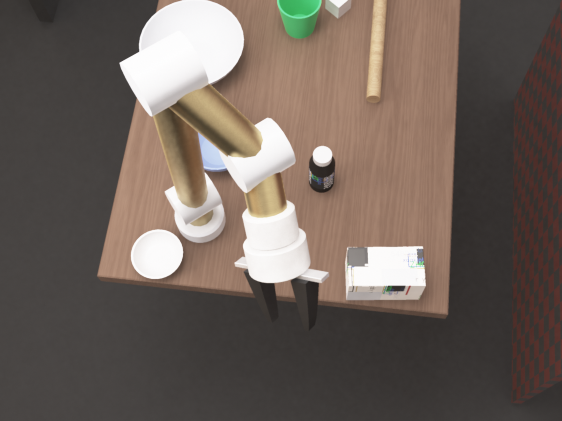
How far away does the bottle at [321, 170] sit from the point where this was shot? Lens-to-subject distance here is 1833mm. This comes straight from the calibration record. It's 1833mm away.
